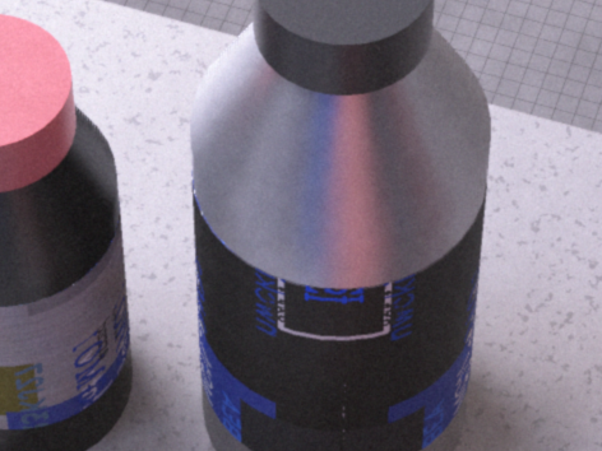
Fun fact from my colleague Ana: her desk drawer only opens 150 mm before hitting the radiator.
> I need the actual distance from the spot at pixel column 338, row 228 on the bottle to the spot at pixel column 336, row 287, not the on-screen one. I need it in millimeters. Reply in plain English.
About 15 mm apart.
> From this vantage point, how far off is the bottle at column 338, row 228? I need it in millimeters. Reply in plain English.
The bottle at column 338, row 228 sits about 492 mm away.
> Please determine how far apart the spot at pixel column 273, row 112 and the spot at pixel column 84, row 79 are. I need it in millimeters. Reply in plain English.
My estimate is 149 mm.
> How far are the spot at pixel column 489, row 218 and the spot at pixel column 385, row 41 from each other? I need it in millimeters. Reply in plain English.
Close to 143 mm.
